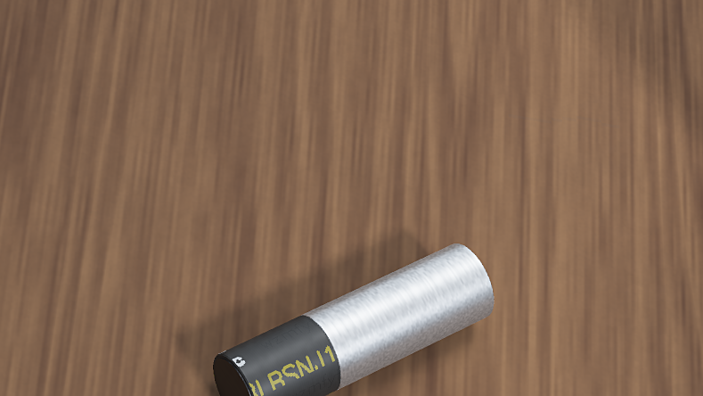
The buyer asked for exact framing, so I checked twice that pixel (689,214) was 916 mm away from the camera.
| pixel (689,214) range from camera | 916 mm. |
